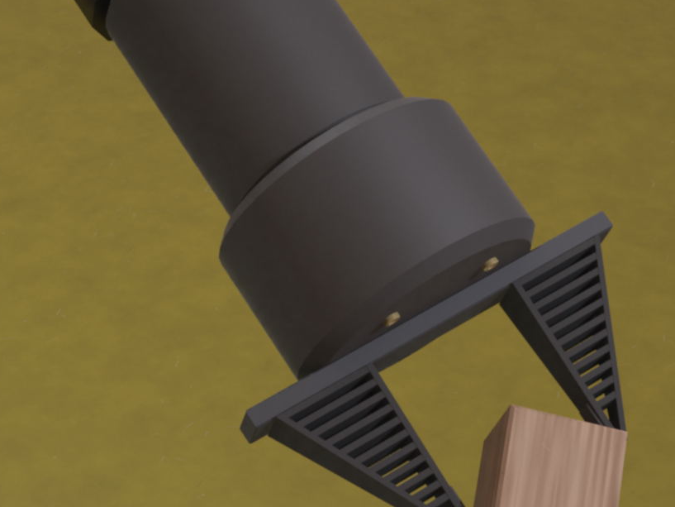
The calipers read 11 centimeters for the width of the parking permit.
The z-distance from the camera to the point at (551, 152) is 310.3 centimeters.
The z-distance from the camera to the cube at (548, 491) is 54.4 centimeters.
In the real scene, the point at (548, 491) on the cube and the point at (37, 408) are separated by 208 centimeters, point to point.
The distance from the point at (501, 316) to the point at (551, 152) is 44.5 centimeters.
